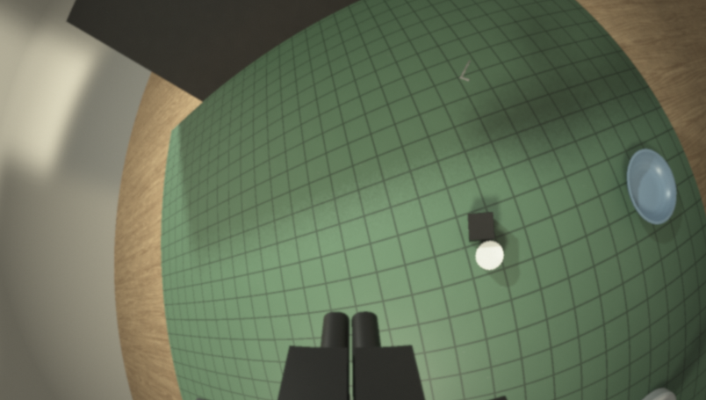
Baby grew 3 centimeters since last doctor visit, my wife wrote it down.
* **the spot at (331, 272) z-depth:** 34.3 centimeters.
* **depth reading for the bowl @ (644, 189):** 18.1 centimeters.
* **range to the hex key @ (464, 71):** 32.3 centimeters.
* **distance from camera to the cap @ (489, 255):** 24.9 centimeters.
